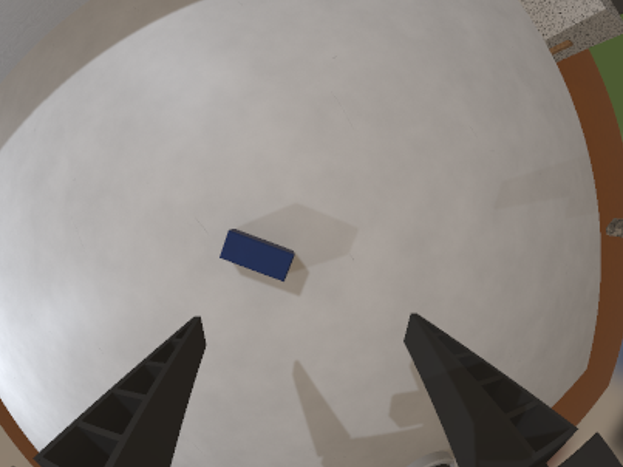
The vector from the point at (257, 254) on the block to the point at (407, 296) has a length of 5.5 in.
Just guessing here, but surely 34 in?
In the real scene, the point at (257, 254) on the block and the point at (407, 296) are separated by 5.5 in, point to point.
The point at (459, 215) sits 8.9 in from the camera.
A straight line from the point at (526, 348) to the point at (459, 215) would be 9.2 in long.
